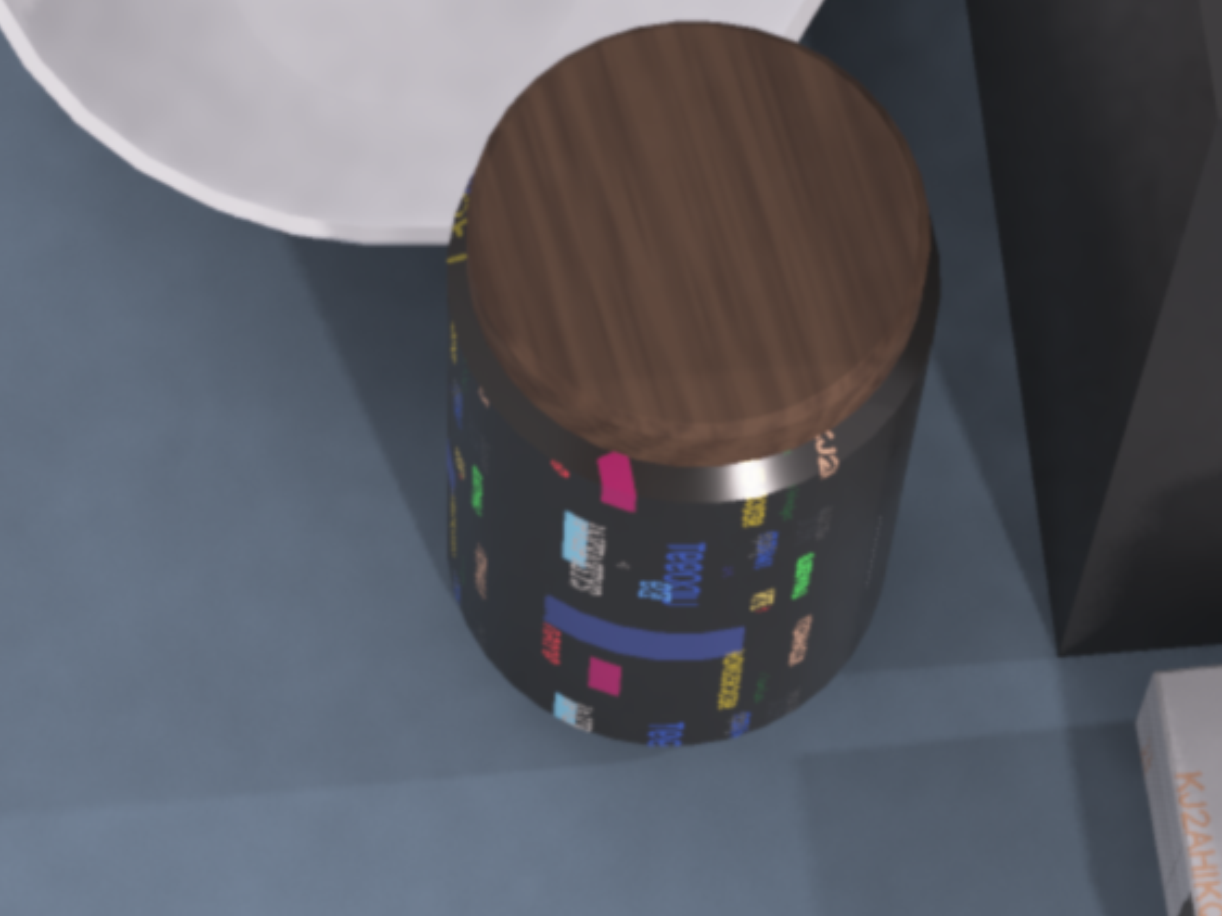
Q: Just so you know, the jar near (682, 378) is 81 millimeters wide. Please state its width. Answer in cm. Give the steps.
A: Actual span = 8.1 cm (as stated)
So the width is 8.1 cm.
